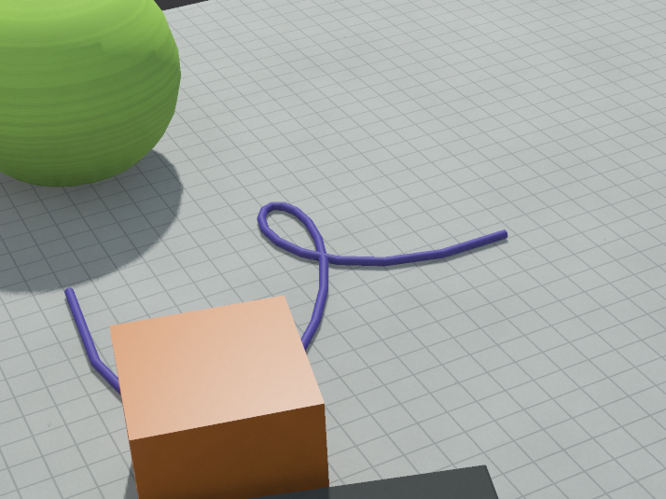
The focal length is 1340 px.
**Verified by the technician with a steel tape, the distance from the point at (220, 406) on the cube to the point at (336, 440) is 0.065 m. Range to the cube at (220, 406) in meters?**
~0.314 m

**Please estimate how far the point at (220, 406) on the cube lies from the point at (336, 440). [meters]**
0.065 m

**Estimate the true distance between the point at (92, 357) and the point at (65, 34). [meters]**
~0.114 m

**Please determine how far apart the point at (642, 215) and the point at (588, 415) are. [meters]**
~0.11 m

